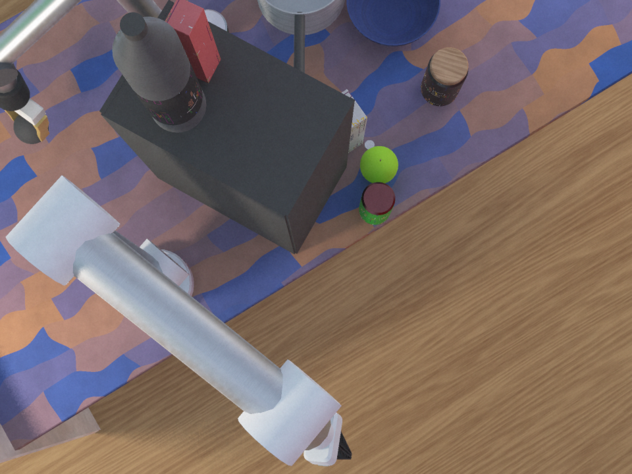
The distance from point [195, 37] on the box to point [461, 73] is 659 mm.
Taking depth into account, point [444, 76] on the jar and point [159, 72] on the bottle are 731 mm apart.
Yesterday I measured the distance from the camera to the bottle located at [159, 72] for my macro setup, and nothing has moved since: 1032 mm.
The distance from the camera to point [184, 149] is 1265 mm.
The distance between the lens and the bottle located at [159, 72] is 1032 mm.
